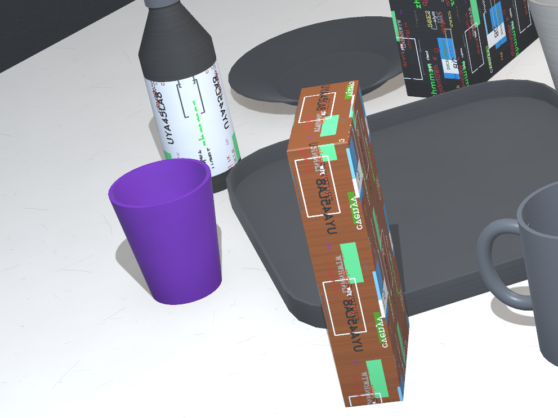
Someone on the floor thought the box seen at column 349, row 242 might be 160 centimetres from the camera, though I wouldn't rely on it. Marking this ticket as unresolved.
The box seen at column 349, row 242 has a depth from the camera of 113.9 centimetres.
